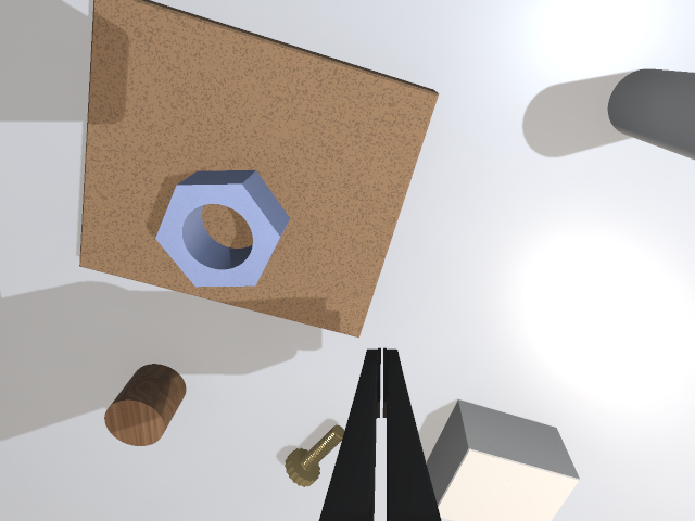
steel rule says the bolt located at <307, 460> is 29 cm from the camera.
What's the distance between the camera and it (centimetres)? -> 29 cm
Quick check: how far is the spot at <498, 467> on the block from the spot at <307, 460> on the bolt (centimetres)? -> Around 11 cm
